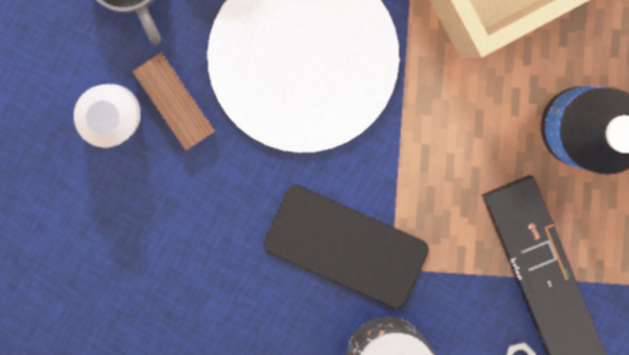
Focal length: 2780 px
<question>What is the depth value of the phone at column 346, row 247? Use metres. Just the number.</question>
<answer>2.61</answer>
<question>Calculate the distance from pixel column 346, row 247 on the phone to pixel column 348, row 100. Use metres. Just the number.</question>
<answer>0.14</answer>
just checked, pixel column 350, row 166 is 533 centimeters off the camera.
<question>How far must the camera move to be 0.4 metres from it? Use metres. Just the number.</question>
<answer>4.93</answer>
